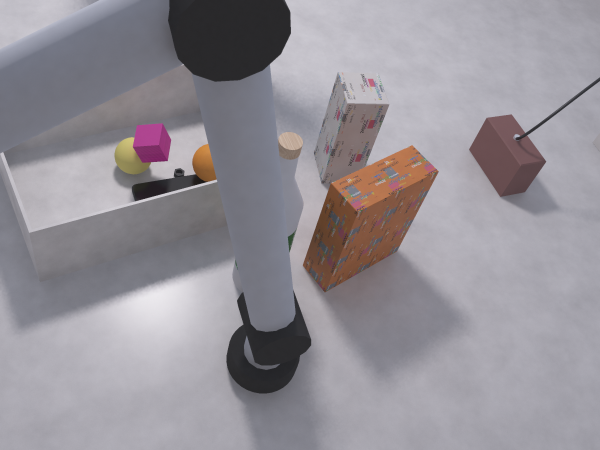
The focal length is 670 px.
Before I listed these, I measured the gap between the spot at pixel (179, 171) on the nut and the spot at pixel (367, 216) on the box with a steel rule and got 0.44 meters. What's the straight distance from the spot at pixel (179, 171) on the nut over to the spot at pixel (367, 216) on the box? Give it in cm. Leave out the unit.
44
